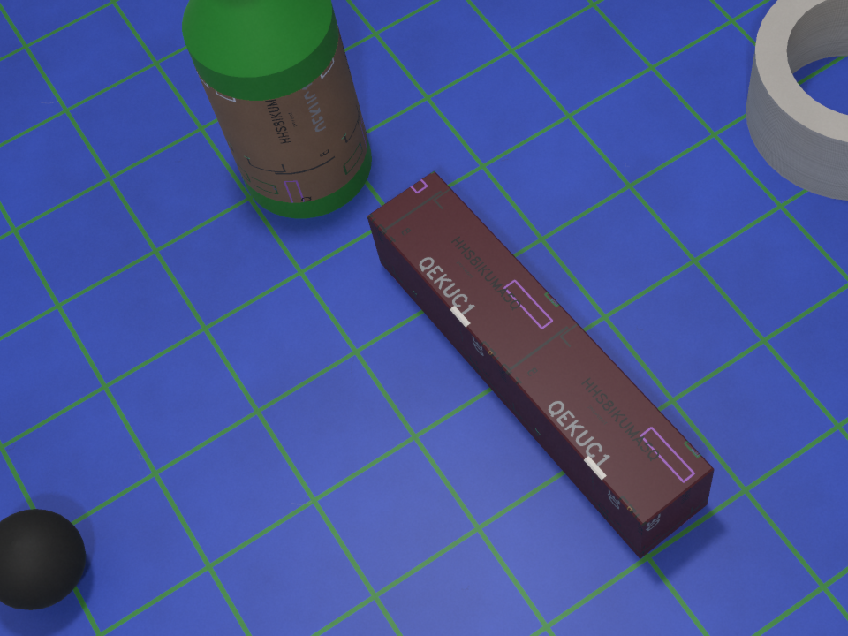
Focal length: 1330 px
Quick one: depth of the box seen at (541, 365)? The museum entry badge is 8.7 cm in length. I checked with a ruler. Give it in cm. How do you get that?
True size ≈ 19.9 cm
Opposite edges: (398, 195), (684, 522)
Size in pixels = sqrt((684 - 398)^2 + (522 - 195)^2) = 434 px
Depth = focal length * true size / size in pixels = 1330 * 19.9 / 434 = 61.0 cm
